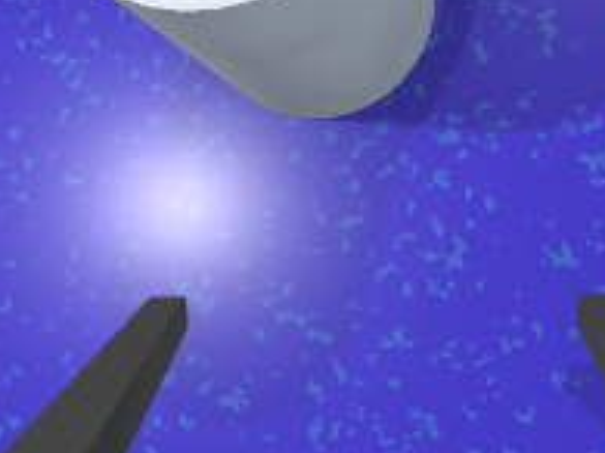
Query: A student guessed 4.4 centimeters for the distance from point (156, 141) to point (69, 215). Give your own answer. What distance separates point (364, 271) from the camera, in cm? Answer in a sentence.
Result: Point (364, 271) is at a depth of 25.6 centimeters.
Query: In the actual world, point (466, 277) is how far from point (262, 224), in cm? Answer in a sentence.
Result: A straight line from point (466, 277) to point (262, 224) would be 6.7 centimeters long.
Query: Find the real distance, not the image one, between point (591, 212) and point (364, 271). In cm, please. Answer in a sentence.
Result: The distance from point (591, 212) to point (364, 271) is 7.2 centimeters.
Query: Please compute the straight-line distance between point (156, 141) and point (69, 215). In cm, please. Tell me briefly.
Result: Straight-line distance, point (156, 141) to point (69, 215): 3.8 centimeters.
